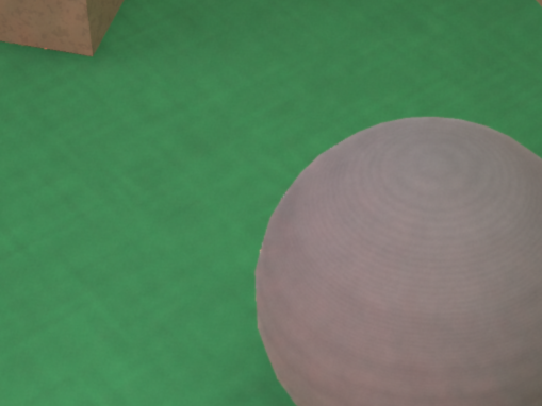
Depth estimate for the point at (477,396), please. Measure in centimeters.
Its depth is about 19.4 centimeters.

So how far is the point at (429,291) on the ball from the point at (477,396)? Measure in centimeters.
1.4 centimeters

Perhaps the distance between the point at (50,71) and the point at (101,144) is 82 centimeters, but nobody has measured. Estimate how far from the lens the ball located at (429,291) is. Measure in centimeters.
The camera is 19 centimeters from the ball located at (429,291).

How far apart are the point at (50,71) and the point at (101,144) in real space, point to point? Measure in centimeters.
Estimated: 2 centimeters.

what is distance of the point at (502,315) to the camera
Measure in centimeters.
Somewhere near 19.1 centimeters.

